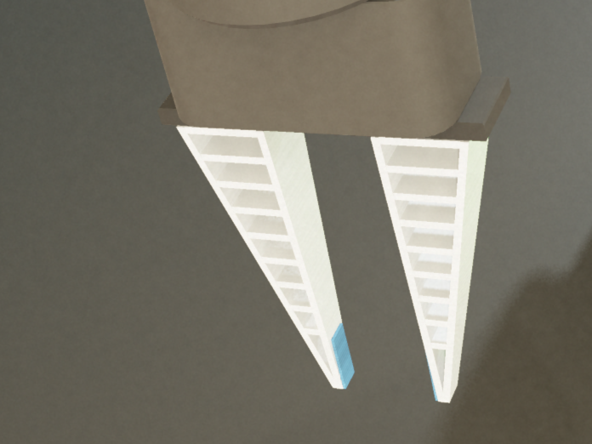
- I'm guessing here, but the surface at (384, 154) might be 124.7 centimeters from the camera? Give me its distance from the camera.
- Roughly 45.1 centimeters from the viewpoint.
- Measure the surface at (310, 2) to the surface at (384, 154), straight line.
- It comes to 6.5 centimeters.
